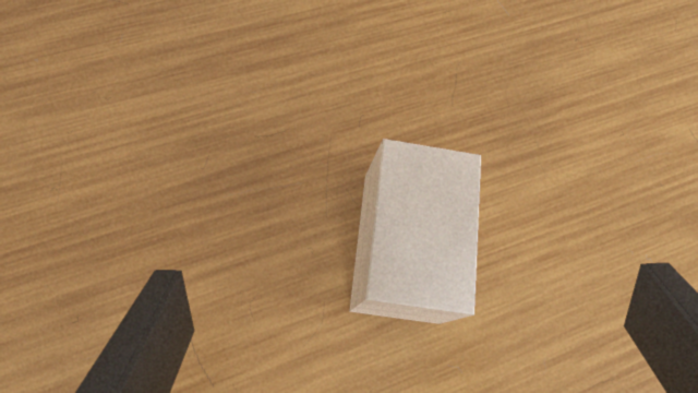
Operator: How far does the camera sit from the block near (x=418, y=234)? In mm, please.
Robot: about 154 mm
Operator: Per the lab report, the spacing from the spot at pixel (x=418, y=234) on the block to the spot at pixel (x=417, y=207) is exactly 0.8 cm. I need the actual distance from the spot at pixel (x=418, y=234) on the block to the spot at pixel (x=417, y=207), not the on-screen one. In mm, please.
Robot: 8 mm
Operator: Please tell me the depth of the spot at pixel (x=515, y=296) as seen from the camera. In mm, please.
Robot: about 190 mm
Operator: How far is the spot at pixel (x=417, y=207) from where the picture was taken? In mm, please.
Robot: about 158 mm
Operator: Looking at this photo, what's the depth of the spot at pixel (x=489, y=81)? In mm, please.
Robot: about 216 mm
